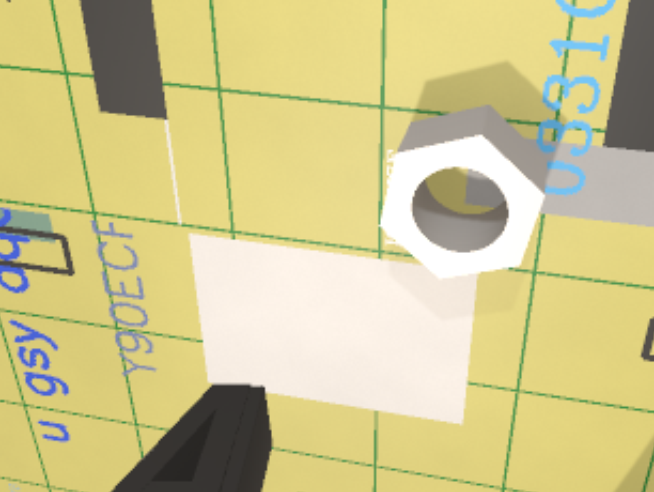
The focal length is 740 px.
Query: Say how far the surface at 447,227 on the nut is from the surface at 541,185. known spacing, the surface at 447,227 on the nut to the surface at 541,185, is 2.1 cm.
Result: 2.1 cm.
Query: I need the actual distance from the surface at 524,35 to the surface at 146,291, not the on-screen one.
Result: Roughly 10 cm.
